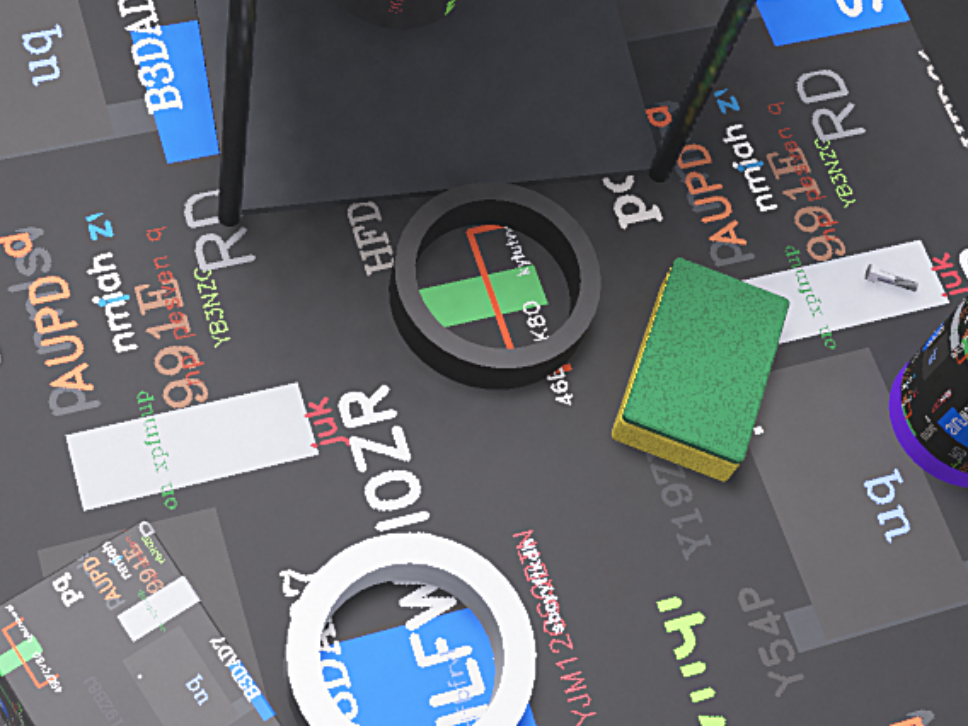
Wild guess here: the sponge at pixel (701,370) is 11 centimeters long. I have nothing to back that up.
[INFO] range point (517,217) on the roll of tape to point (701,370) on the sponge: 11.4 centimeters
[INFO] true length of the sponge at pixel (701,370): 9 centimeters
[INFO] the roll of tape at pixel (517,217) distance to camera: 83.4 centimeters
